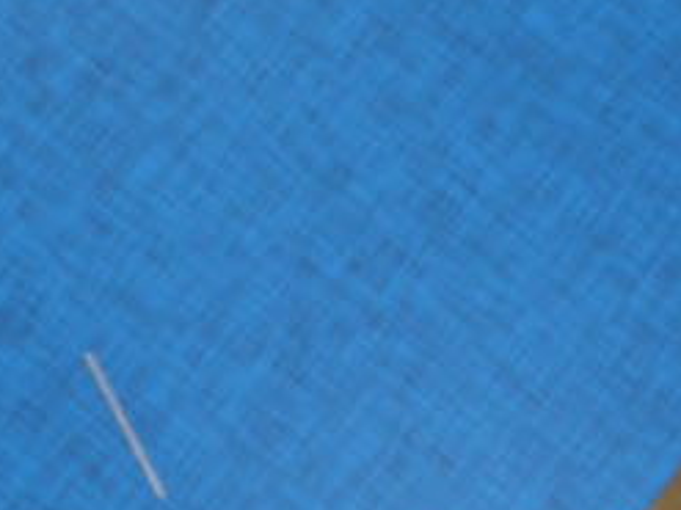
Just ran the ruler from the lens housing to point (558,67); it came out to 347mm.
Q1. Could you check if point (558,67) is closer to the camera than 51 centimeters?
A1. Yes

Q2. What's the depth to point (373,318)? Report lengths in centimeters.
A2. 33.4 centimeters.

